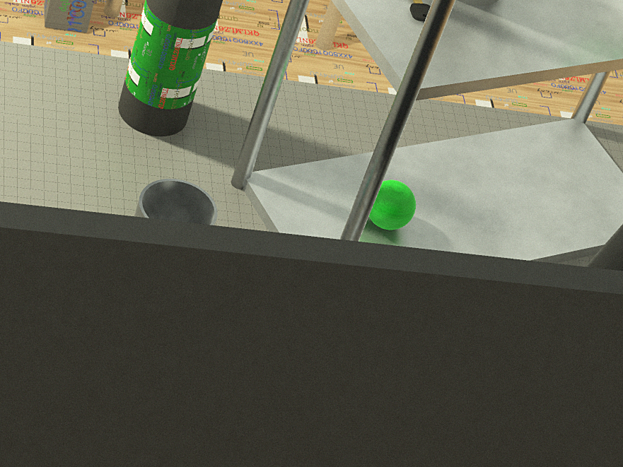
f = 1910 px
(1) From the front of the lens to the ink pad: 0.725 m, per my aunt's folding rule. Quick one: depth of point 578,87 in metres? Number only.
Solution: 3.511
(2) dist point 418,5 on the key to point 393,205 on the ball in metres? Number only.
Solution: 0.255
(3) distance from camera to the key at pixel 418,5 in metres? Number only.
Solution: 1.799
